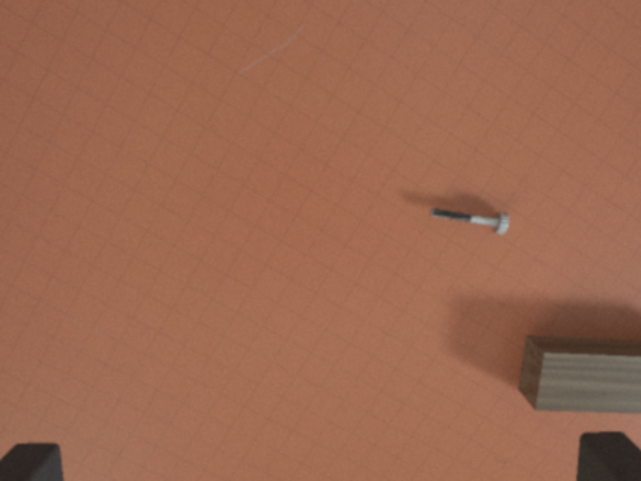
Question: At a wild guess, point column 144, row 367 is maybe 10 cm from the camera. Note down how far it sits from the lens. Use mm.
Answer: 180

